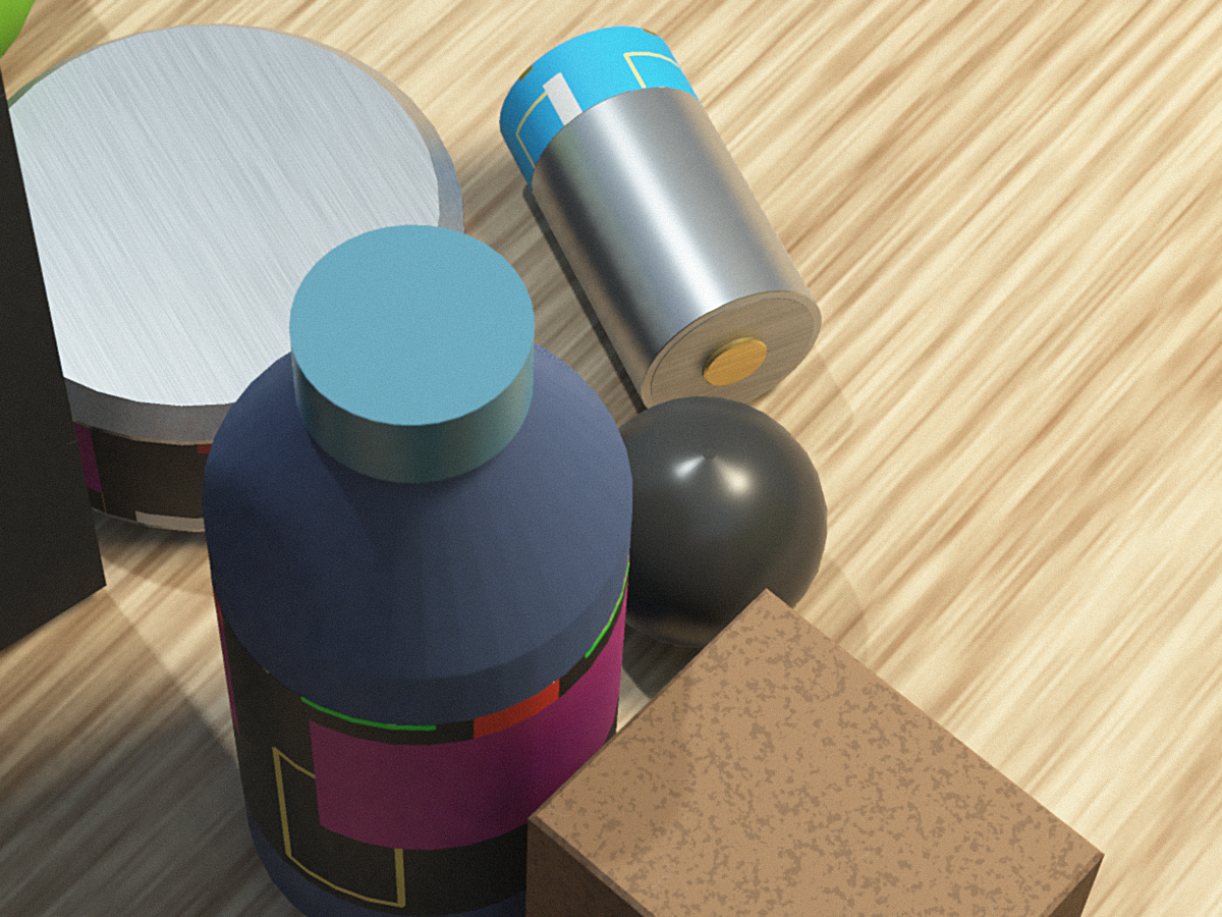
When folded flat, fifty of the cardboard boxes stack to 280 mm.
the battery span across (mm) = 33
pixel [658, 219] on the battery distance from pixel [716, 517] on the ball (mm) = 61
